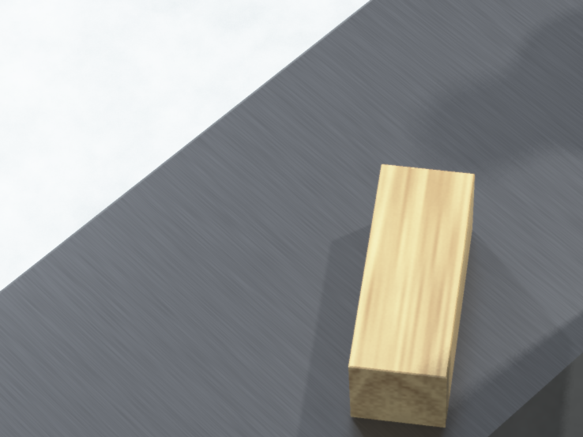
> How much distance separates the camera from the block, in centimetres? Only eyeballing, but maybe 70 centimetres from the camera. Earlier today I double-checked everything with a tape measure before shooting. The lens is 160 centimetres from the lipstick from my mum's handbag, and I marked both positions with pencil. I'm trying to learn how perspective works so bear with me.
77.6 centimetres
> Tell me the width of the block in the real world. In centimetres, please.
3.5 centimetres
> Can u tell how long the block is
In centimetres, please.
9.2 centimetres
